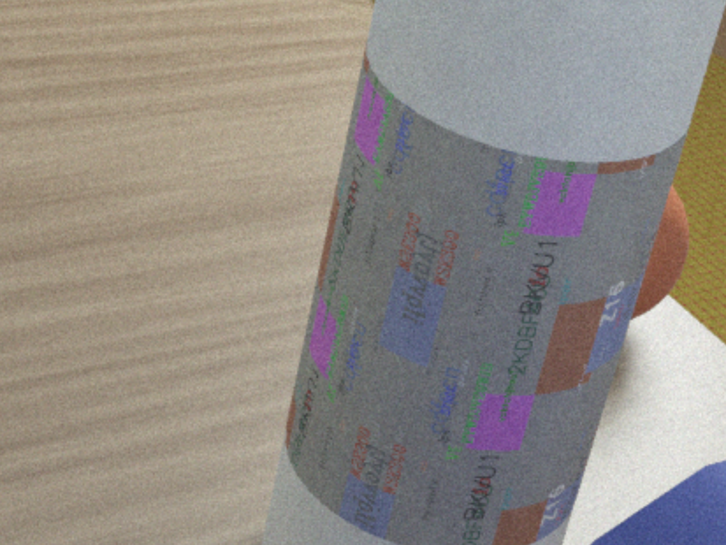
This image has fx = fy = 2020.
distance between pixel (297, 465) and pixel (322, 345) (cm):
3.6
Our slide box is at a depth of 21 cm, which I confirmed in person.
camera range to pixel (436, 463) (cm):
47.2
